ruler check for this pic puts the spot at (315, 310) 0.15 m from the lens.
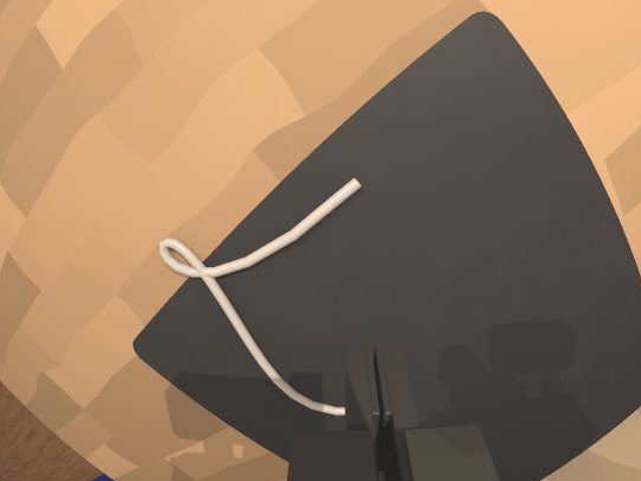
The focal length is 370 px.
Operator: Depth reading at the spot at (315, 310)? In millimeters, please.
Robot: 150
